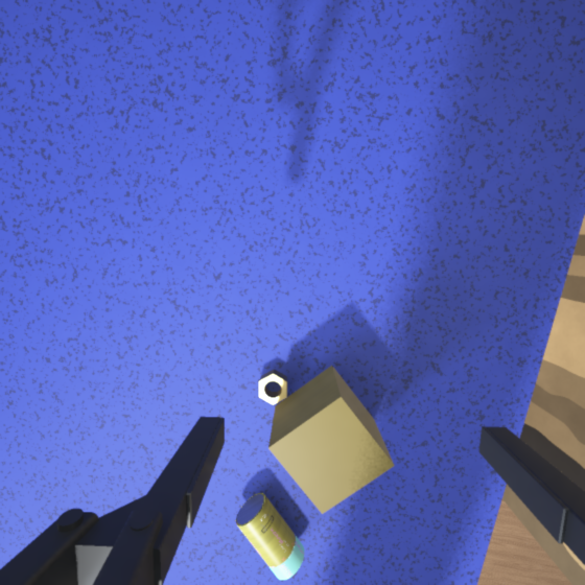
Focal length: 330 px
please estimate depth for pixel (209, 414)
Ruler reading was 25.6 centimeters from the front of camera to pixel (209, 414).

25.6 centimeters

